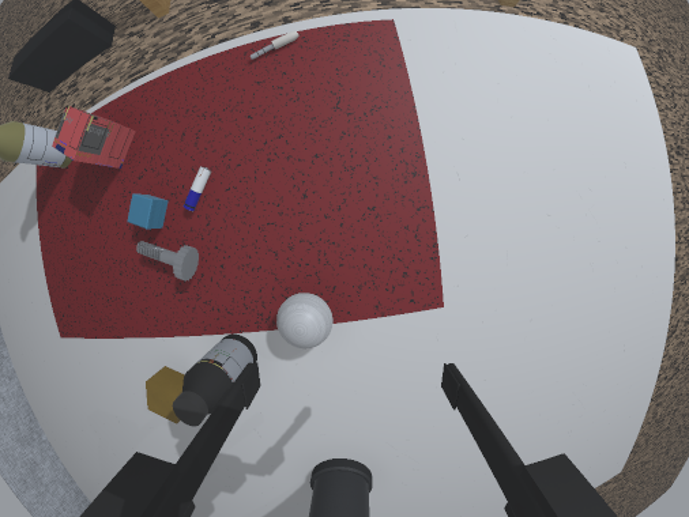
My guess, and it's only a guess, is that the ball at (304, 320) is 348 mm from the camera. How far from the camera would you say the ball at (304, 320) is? 265 mm
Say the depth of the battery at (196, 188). 294 mm
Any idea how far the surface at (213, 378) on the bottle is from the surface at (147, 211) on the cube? 196 mm
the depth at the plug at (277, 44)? 272 mm
